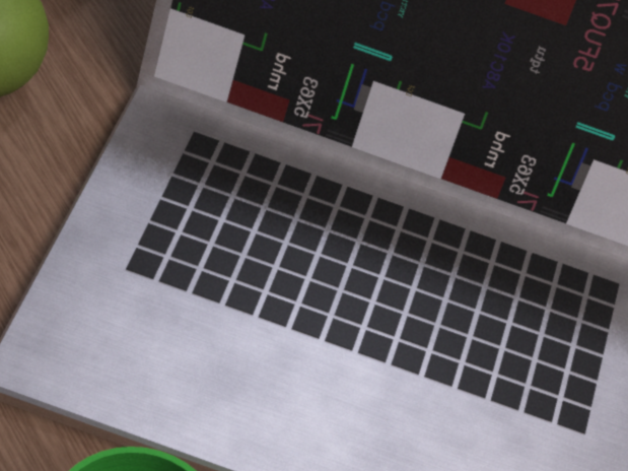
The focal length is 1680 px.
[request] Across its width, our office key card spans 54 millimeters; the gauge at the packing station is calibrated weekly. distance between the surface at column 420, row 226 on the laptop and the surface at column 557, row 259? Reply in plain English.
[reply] In the real scene, the surface at column 420, row 226 on the laptop and the surface at column 557, row 259 are separated by 83 millimeters, point to point.
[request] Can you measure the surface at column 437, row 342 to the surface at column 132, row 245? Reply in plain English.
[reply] The segment joining the surface at column 437, row 342 and the surface at column 132, row 245 has a length of 175 millimeters.
